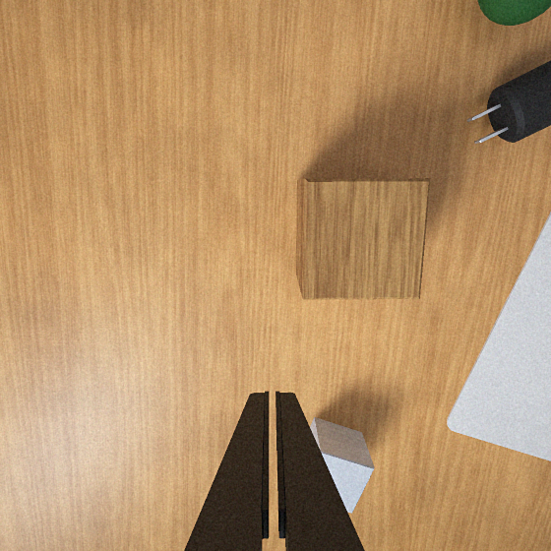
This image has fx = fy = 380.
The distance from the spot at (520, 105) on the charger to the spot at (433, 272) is 0.1 metres.
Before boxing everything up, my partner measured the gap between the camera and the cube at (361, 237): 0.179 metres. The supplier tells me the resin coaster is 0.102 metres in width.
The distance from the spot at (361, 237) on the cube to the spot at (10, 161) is 0.208 metres.
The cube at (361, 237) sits 0.179 metres from the camera.
